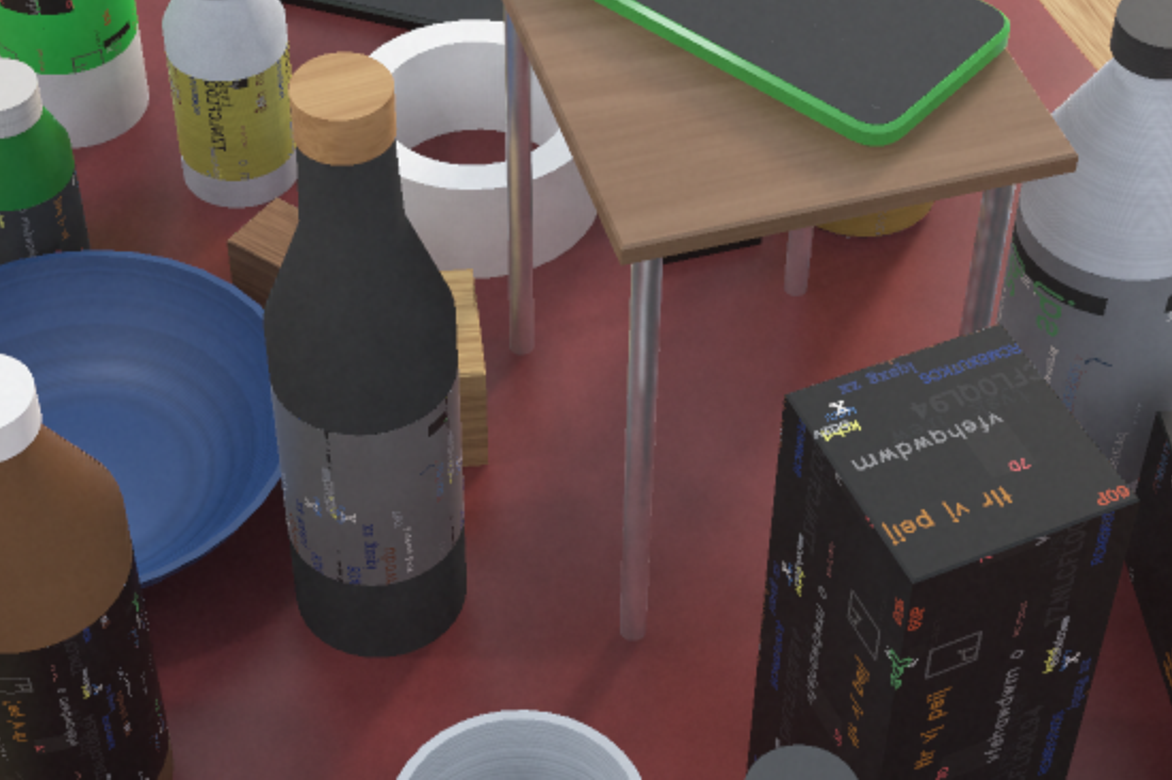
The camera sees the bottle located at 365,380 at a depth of 728 millimeters.
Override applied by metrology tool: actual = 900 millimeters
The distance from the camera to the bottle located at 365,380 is 900 millimeters.
